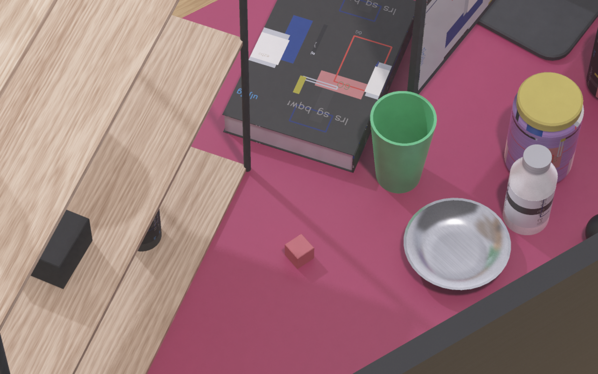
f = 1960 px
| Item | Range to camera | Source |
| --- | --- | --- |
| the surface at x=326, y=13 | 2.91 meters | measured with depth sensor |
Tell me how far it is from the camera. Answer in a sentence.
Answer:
I'll go with the given 2.91 meters.
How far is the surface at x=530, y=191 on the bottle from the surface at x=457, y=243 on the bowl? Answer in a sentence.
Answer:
I get 0.14 meters.
